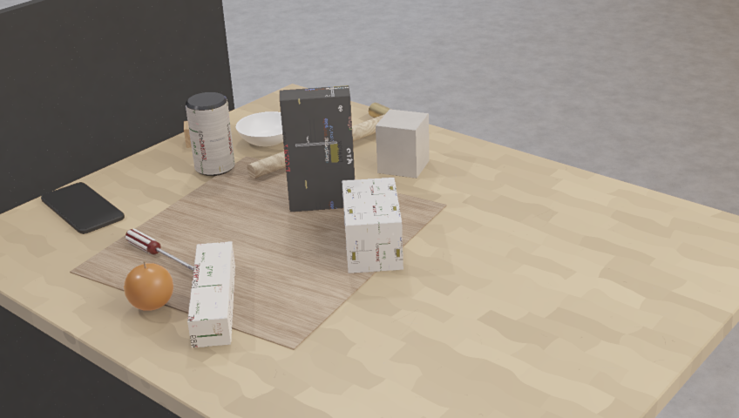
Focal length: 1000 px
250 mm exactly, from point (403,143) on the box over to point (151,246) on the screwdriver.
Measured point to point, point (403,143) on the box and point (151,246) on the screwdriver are 250 mm apart.
